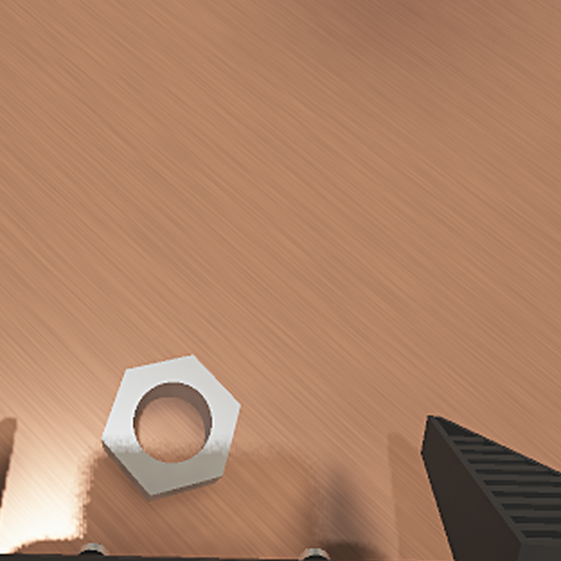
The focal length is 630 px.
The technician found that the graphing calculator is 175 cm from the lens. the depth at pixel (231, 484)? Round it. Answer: Approx. 18 cm.
